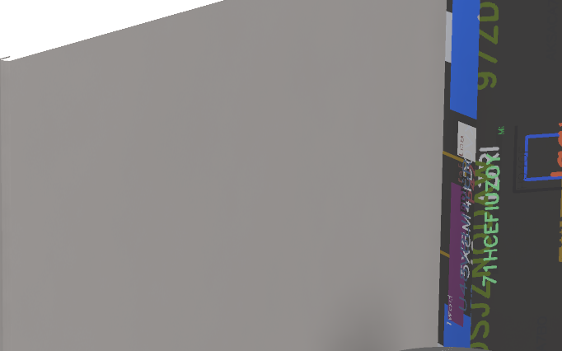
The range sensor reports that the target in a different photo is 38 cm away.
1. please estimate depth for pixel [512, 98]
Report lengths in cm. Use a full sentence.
Along the camera's viewing axis, pixel [512, 98] is 128.9 cm out.
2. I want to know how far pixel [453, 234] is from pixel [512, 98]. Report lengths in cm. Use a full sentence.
Measured point to point, pixel [453, 234] and pixel [512, 98] are 7.4 cm apart.
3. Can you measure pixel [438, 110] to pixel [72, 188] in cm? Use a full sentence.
Measured in 3D, the distance from pixel [438, 110] to pixel [72, 188] is 35.9 cm.
